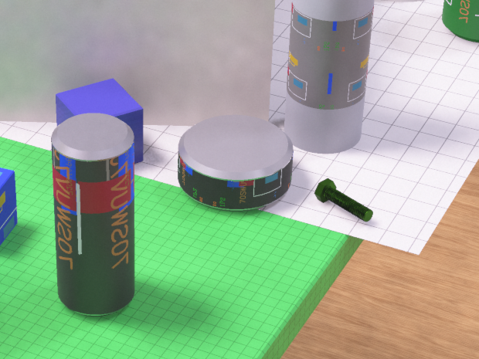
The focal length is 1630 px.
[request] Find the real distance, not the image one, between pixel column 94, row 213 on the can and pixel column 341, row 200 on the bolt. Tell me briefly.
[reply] 22.9 centimeters
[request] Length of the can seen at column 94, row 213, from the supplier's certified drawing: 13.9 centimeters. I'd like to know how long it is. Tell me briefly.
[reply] Using the given value, 13.9 centimeters.
